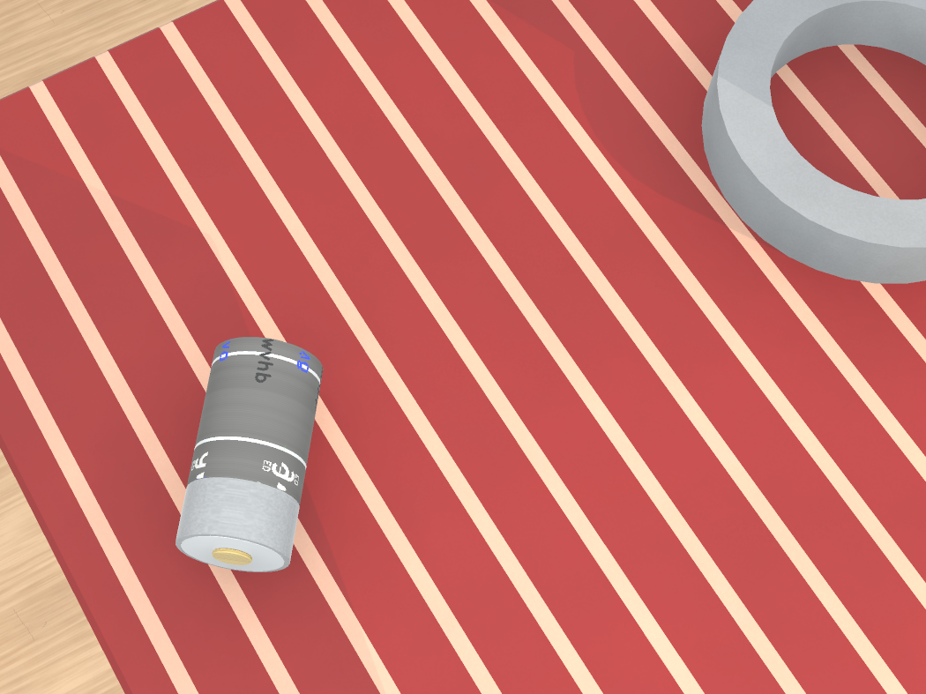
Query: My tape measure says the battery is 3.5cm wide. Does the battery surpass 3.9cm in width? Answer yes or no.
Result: no
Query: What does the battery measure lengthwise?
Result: ~7.3cm
